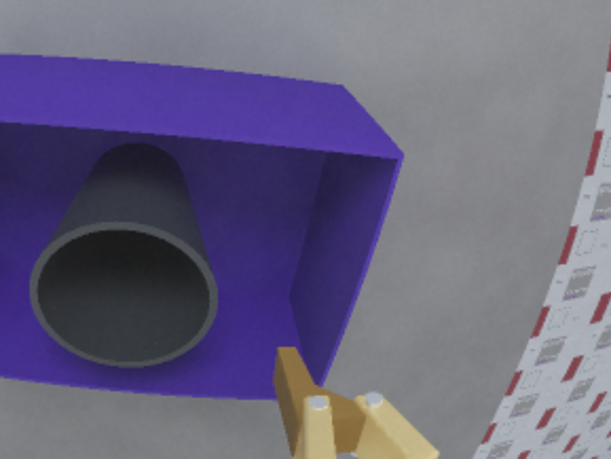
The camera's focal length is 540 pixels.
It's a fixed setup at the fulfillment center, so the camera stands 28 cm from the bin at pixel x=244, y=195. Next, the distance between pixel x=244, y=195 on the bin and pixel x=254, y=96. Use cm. Approximately 7.3 cm
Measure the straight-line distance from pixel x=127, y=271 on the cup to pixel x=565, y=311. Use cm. Approximately 157.3 cm
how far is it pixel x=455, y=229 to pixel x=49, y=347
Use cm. Approximately 24 cm
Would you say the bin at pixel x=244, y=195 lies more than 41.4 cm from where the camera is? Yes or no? No
